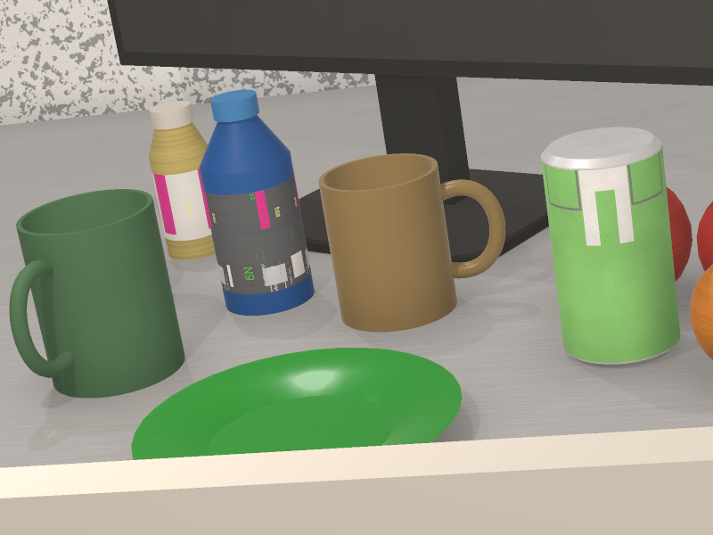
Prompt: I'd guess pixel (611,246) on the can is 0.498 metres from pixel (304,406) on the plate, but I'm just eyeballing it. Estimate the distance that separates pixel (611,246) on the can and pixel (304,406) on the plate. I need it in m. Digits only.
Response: 0.192

